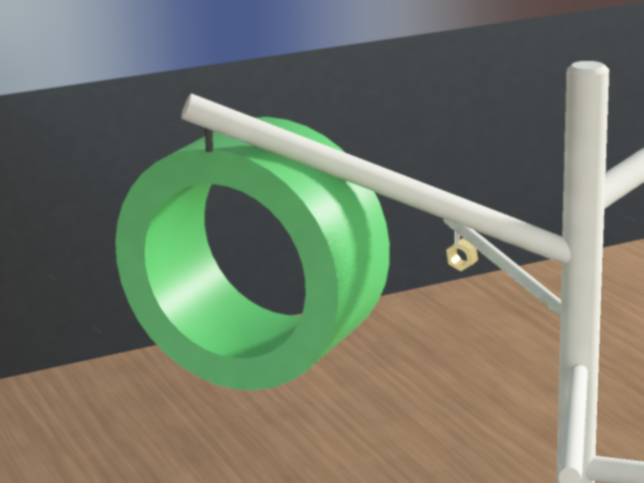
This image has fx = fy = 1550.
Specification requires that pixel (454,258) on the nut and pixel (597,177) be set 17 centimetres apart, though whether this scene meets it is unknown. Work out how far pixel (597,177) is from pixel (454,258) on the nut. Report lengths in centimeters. 13.8 centimetres.
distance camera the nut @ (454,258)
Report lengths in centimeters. 75.9 centimetres.
